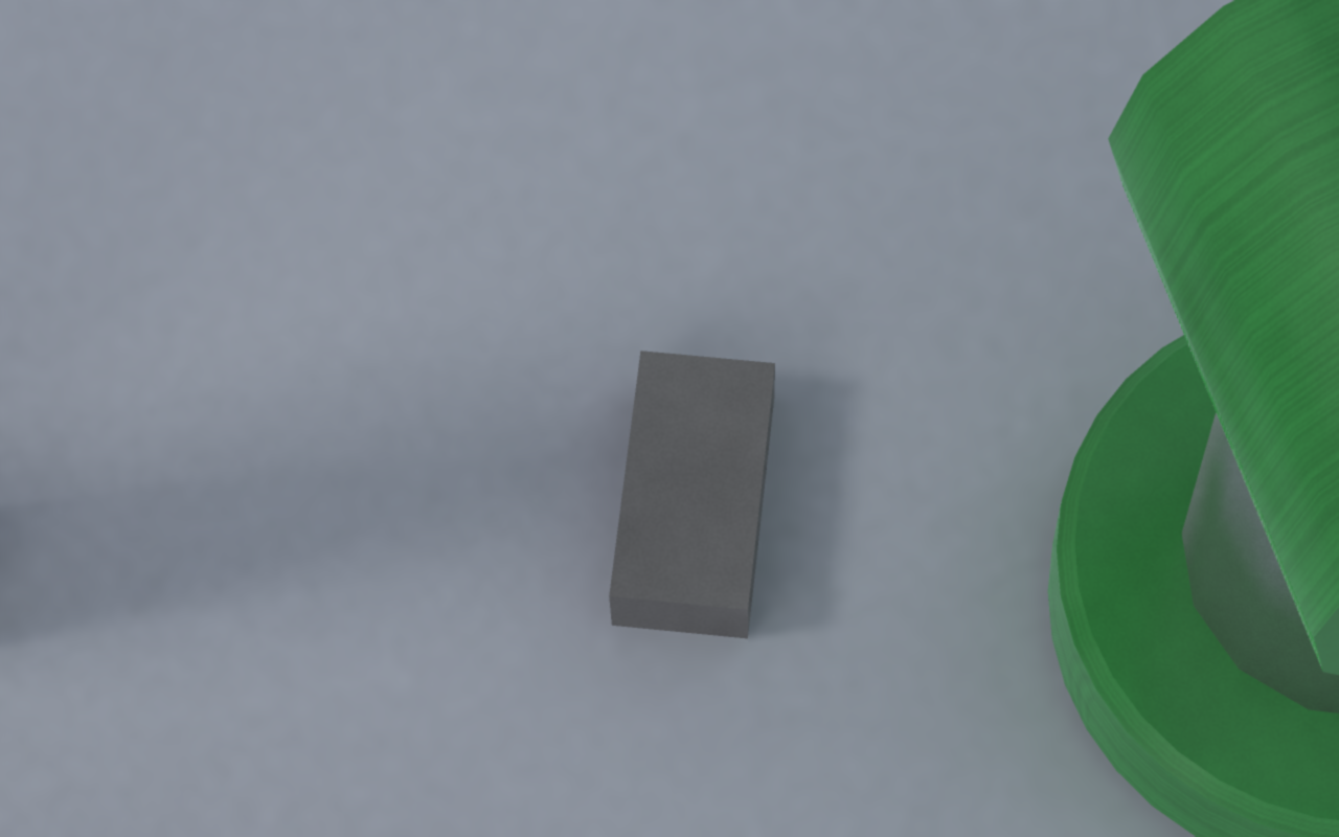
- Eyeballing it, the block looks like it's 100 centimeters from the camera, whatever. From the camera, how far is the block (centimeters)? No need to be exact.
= 87
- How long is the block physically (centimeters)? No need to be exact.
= 7
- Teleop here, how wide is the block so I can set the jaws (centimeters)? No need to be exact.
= 3
